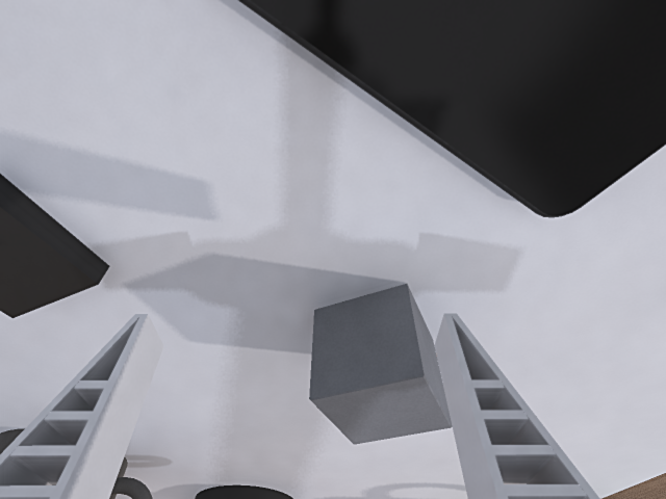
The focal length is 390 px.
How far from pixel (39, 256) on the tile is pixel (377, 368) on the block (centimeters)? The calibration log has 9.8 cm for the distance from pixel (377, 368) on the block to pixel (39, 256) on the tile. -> 9.8 cm
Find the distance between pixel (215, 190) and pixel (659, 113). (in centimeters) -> Roughly 10.1 cm
